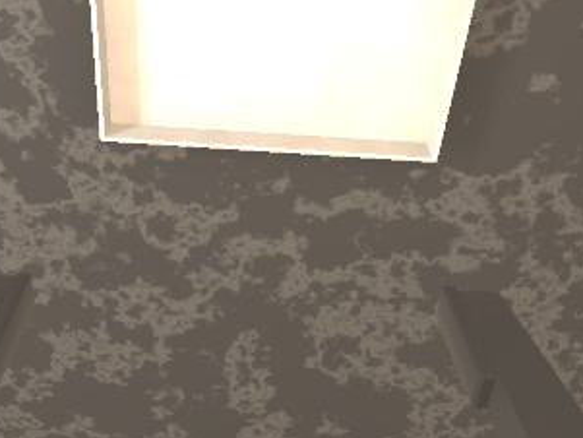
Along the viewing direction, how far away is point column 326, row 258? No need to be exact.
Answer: 44 centimeters
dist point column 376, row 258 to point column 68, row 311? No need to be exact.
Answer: 23 centimeters
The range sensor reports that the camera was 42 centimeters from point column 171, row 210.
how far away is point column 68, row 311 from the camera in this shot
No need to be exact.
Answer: 47 centimeters
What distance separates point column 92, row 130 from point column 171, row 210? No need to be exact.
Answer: 8 centimeters
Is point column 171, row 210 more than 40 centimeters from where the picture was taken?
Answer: yep
